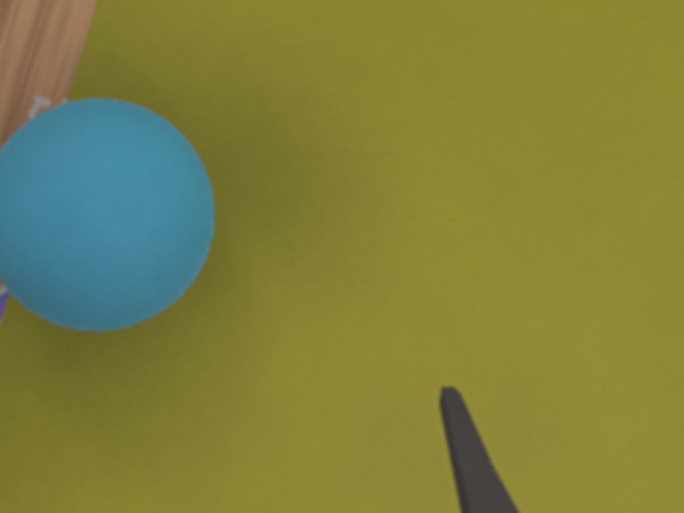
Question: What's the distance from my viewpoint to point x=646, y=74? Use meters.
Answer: Roughly 0.294 metres from the viewpoint.

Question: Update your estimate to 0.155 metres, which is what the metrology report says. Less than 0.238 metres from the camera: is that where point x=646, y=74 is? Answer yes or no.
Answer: yes

